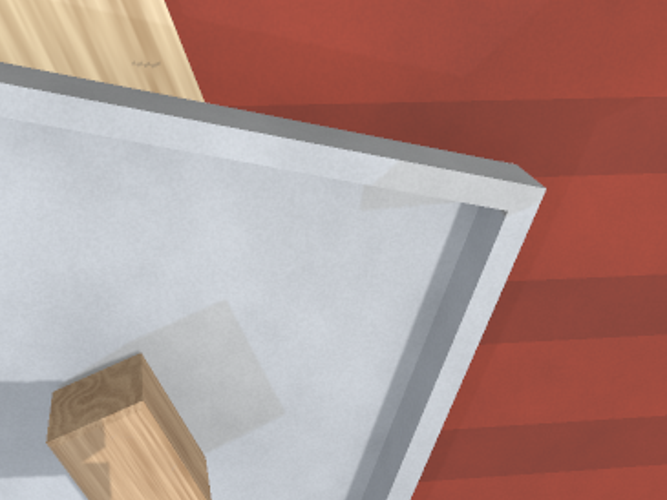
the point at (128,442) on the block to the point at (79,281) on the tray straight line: 4cm
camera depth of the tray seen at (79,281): 19cm
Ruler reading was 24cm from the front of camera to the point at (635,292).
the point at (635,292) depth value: 24cm
